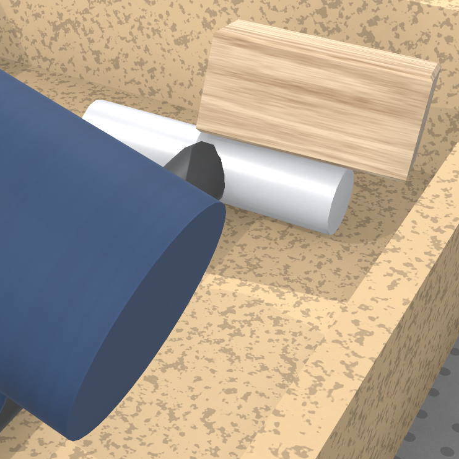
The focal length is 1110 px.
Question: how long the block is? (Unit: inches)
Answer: Along its longest axis, the block measures 3.3 inches.

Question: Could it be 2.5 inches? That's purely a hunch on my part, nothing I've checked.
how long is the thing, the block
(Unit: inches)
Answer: The longest visible dimension of the block is 3.3 inches.

